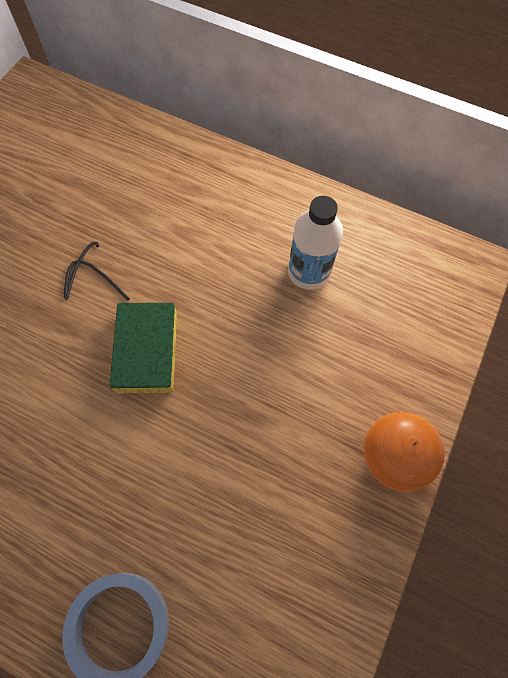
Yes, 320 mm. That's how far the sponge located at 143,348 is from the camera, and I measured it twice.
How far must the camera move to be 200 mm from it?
120 mm.
